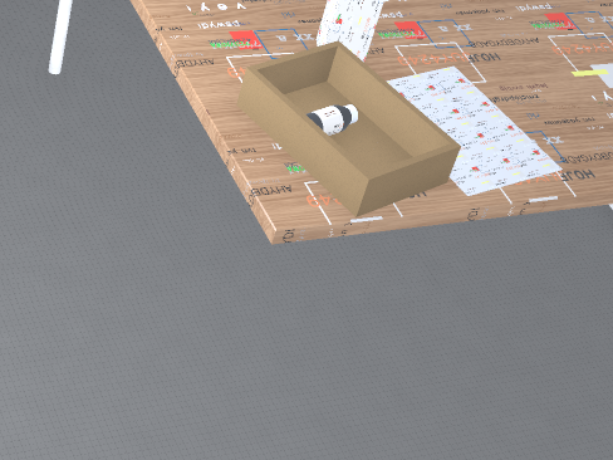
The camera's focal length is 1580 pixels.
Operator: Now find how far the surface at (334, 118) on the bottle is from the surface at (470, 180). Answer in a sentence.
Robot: The Euclidean distance from the surface at (334, 118) on the bottle to the surface at (470, 180) measures 24 cm.
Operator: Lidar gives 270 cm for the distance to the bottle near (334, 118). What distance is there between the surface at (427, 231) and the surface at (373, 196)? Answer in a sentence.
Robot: The distance from the surface at (427, 231) to the surface at (373, 196) is 119 cm.
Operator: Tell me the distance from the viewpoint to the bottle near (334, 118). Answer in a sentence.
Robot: The bottle near (334, 118) has a depth from the camera of 270 cm.
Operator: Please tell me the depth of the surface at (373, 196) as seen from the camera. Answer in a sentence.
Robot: The surface at (373, 196) sits 258 cm from the camera.
